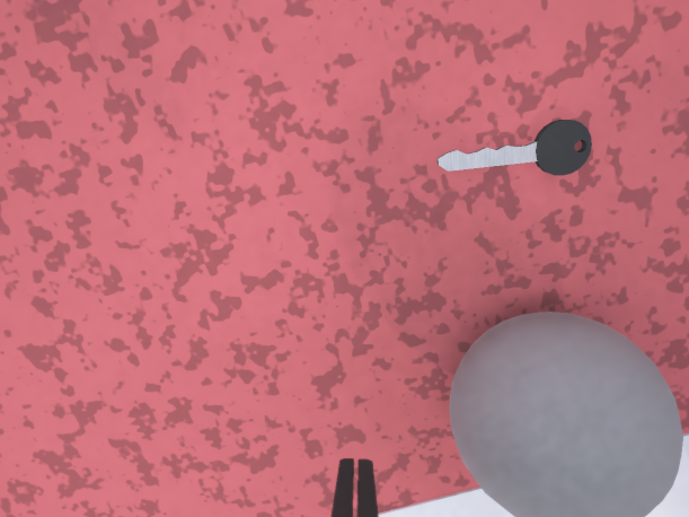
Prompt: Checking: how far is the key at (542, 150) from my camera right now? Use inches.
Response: 5.9 in or so.

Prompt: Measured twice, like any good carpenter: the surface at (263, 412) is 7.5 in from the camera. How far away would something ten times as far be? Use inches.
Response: Going by the figure you gave, it's 75 in.

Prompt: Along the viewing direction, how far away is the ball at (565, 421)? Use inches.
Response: It's 4.7 in away.

